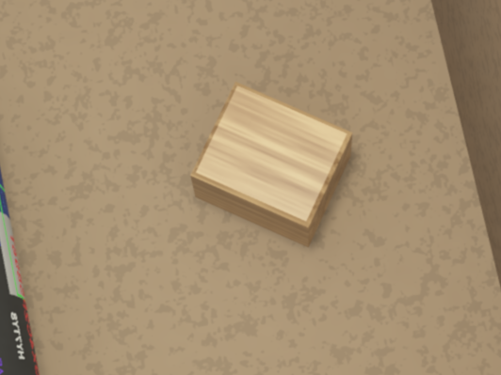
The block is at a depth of 710 mm.
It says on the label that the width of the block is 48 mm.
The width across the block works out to 48 mm.
